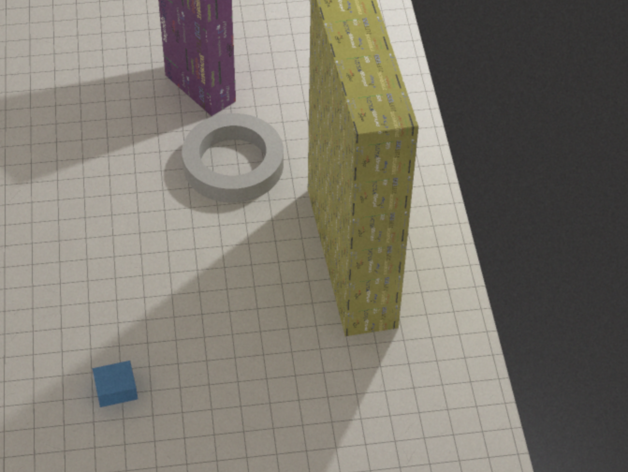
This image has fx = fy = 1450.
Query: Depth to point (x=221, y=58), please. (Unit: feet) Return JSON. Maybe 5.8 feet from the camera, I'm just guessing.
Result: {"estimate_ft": 5.4}
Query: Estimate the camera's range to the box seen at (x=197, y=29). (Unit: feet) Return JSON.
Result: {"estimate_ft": 5.3}
